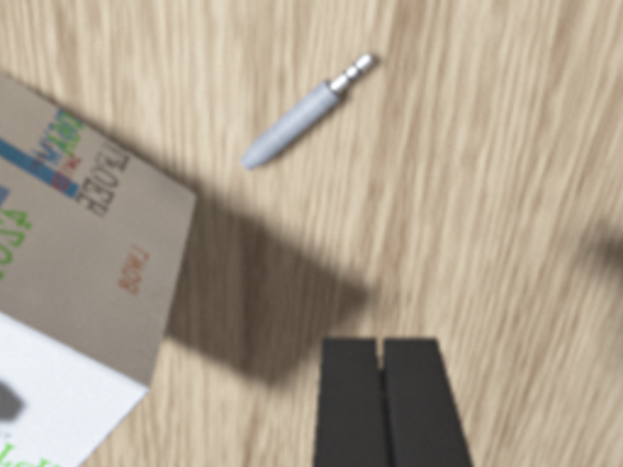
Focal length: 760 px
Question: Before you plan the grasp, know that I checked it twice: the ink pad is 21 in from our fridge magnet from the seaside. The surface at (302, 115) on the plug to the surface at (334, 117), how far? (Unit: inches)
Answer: 0.5

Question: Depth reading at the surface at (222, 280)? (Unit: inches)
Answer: 9.8

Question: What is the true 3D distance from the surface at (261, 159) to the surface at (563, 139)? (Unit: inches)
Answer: 3.5

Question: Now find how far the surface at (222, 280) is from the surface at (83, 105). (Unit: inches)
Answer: 2.8

